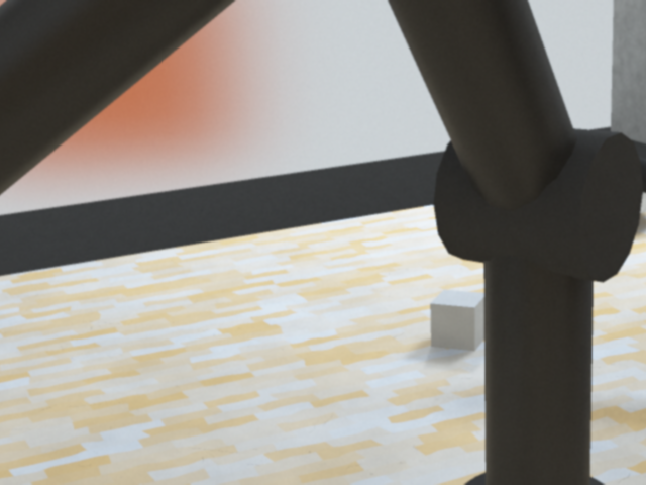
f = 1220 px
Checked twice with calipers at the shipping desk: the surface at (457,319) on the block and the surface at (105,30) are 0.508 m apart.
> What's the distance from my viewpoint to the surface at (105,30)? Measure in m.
~0.386 m
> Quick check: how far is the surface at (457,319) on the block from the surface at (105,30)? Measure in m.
0.508 m
